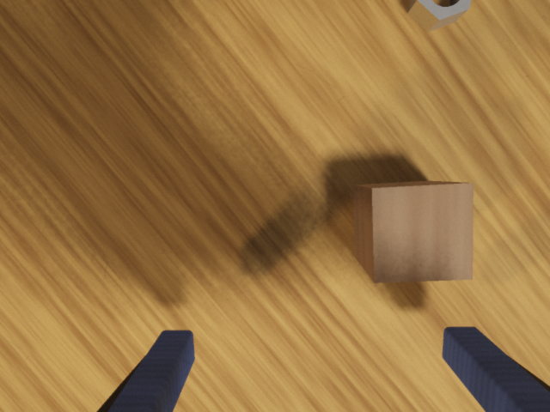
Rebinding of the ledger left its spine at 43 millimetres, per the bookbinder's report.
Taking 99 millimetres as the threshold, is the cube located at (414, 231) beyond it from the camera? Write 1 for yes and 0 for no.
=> 0
